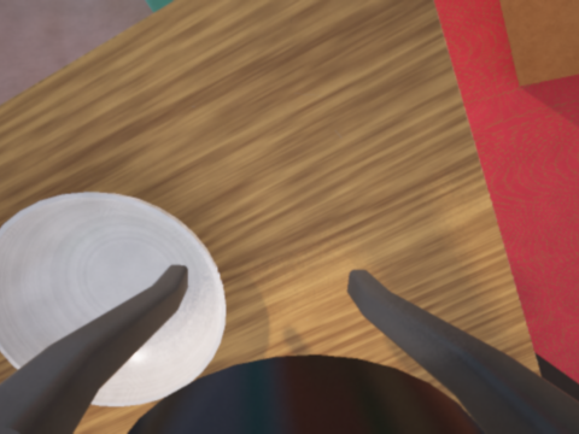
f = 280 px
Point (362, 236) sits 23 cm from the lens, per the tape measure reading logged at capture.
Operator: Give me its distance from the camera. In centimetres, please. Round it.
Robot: 23 cm
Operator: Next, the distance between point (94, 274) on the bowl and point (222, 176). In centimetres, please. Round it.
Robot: around 13 cm
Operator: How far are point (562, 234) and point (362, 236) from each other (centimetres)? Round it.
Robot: around 149 cm
